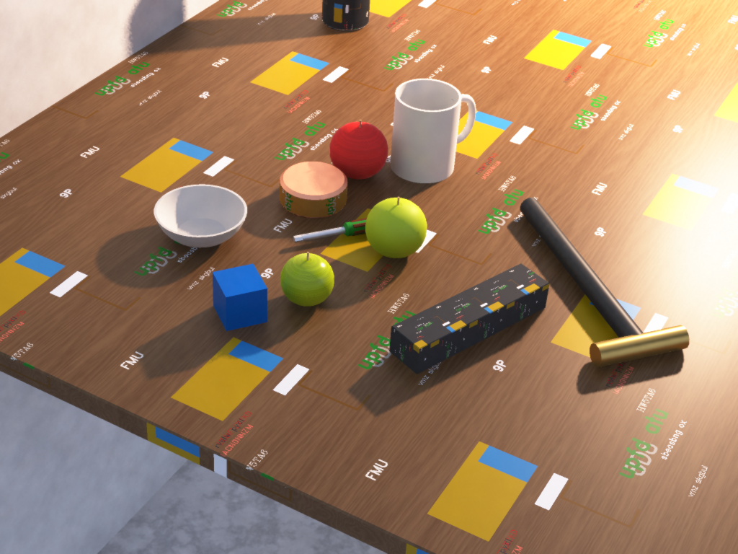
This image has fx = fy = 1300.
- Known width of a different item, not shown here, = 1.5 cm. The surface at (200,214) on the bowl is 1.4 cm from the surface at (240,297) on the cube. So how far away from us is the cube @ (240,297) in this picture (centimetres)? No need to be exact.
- 142 cm
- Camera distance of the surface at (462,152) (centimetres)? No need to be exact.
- 176 cm
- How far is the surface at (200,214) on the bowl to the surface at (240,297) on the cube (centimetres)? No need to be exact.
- Roughly 22 cm. The 1.4 cm figure must have the wrong number or unit.
